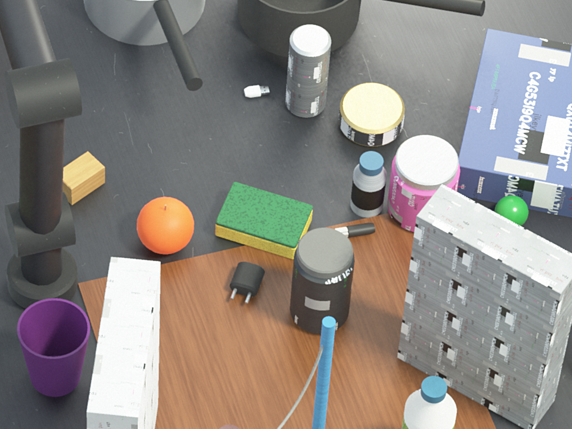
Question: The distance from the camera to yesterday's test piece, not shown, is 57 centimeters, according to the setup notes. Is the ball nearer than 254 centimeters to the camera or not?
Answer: No.

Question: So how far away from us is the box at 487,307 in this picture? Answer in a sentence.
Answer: The box at 487,307 has a depth from the camera of 339 centimeters.

